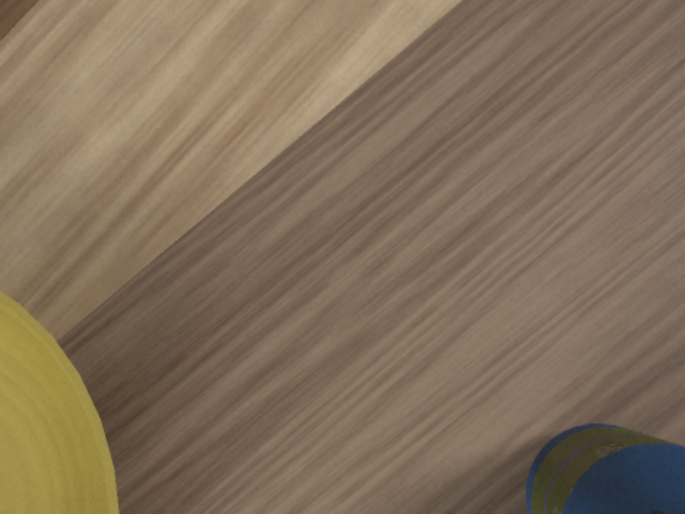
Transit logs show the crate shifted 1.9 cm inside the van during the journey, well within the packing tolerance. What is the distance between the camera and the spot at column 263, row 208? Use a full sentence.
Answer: The range from the camera to the spot at column 263, row 208 is 28.6 cm.
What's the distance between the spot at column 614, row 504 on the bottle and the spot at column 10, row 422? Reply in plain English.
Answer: Straight-line distance, the spot at column 614, row 504 on the bottle to the spot at column 10, row 422: 21.8 cm.
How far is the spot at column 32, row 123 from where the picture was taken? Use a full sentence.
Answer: In camera coordinates, the spot at column 32, row 123 has a depth of 30.5 cm.
